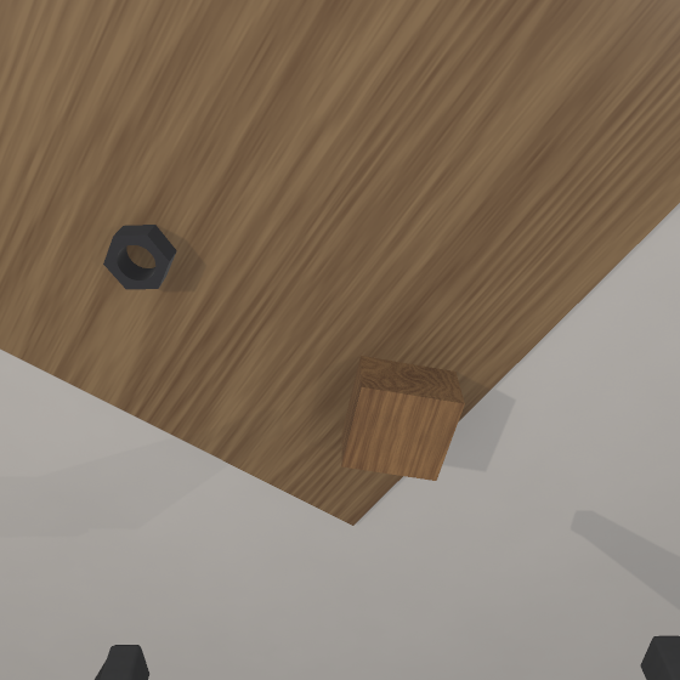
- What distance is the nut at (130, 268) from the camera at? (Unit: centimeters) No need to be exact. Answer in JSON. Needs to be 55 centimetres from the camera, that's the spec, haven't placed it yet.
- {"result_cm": 20}
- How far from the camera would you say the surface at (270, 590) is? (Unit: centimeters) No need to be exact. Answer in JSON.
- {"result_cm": 30}
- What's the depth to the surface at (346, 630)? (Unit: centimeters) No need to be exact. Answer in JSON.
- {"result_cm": 32}
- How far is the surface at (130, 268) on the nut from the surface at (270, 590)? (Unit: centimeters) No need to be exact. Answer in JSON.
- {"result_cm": 18}
